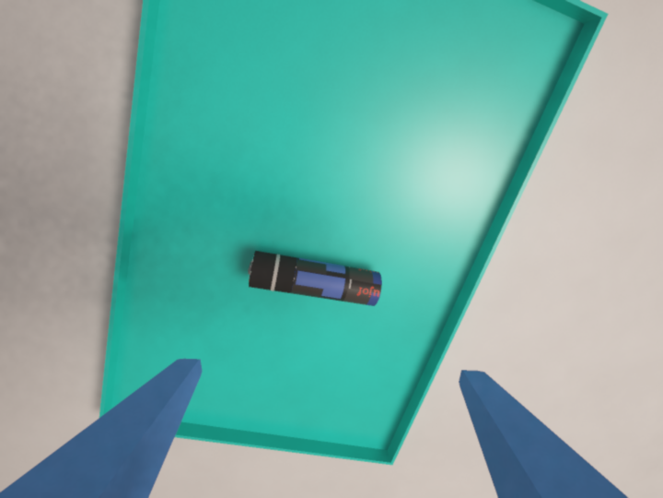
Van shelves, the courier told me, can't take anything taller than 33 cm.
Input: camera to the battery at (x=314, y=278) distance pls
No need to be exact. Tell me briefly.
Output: Its depth is about 16 cm.
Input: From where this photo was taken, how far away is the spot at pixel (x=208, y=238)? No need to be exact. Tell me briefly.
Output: 17 cm, roughly.
